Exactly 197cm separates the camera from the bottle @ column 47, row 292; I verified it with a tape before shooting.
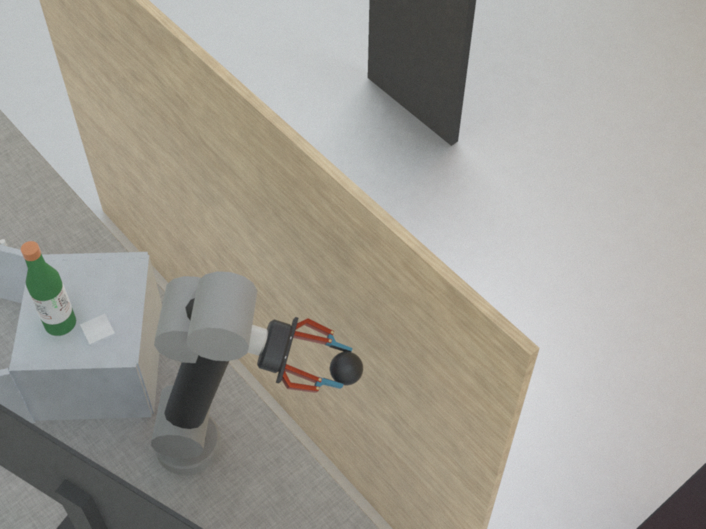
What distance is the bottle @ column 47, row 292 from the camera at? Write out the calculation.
Depth = 197.0 cm, as given
So the depth is 197.0 cm.
